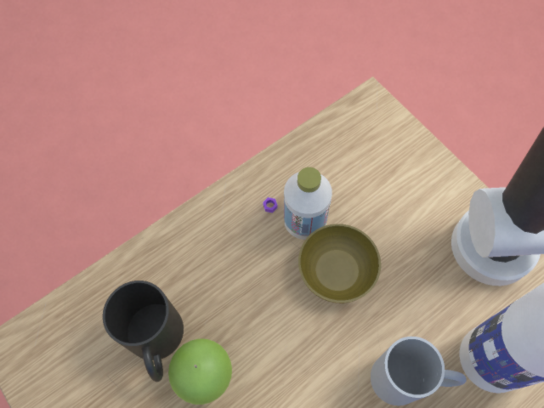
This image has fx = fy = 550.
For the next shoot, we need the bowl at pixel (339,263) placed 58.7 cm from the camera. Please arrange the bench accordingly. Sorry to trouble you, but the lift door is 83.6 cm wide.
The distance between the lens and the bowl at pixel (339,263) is 78.5 cm.
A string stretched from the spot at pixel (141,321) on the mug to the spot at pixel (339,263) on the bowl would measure 28.7 cm.
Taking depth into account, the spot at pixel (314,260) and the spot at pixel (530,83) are 138.8 cm apart.
